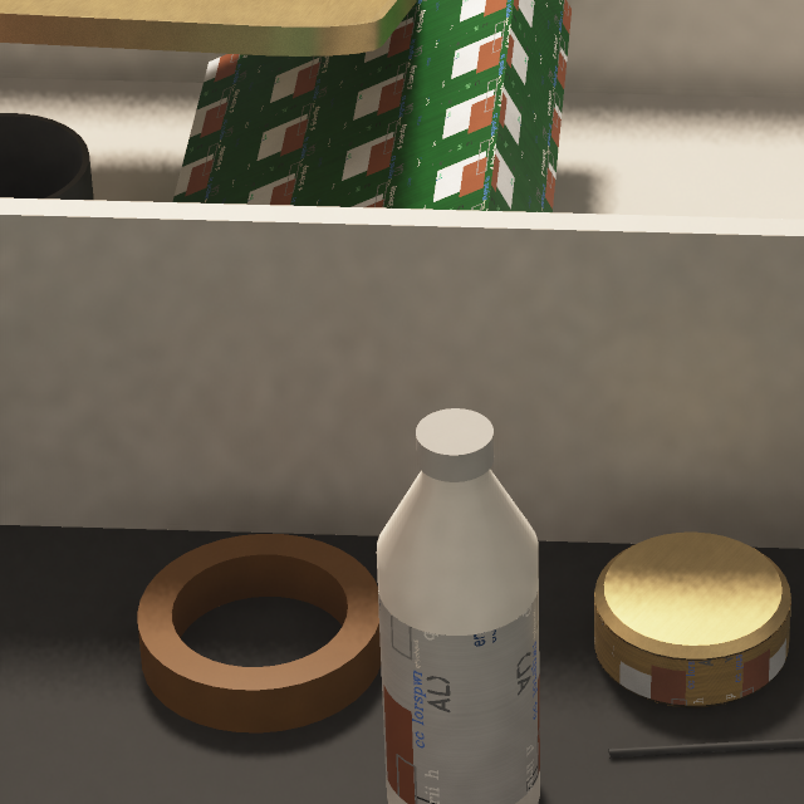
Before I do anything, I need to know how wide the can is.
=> 0.08 m
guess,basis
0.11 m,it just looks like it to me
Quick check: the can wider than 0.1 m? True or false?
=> false
